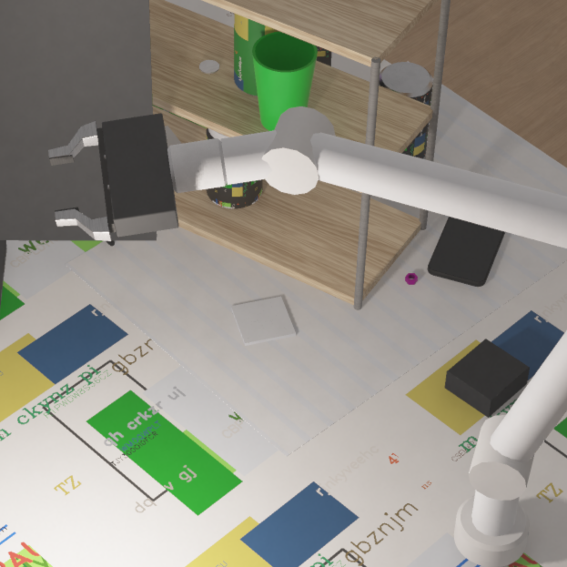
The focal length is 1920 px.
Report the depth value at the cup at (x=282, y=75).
About 6.8 ft.

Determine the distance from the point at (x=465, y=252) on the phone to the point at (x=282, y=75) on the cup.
About 1.2 ft.

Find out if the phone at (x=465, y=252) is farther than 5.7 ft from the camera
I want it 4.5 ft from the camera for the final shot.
Yes.

